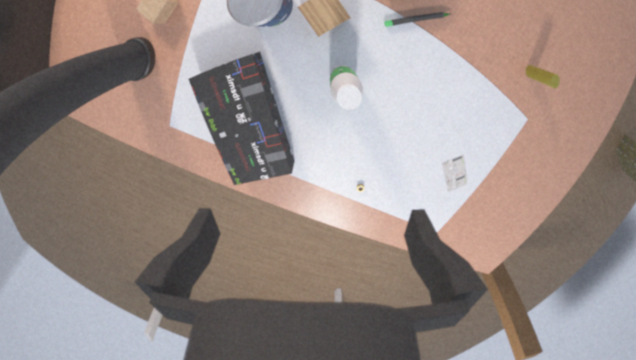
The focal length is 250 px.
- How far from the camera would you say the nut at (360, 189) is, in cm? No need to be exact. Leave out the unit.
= 53
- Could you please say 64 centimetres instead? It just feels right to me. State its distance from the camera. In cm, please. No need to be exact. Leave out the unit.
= 53
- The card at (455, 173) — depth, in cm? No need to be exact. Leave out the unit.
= 51
